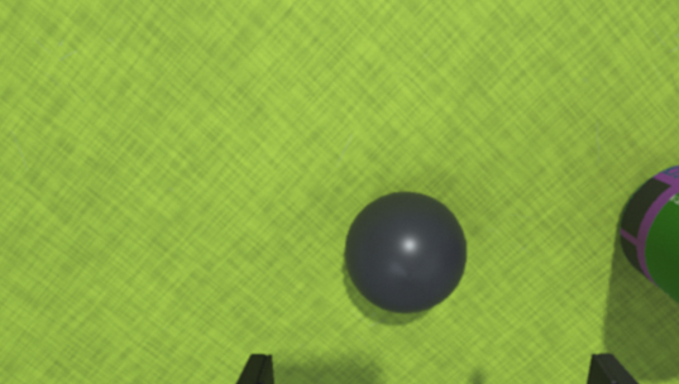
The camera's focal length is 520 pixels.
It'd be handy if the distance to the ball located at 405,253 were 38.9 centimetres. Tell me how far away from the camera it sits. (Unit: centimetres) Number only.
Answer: 24.5
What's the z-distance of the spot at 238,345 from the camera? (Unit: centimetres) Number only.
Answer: 33.6
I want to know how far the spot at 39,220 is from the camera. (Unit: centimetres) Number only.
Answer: 32.2
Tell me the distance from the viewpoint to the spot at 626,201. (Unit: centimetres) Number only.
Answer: 29.7
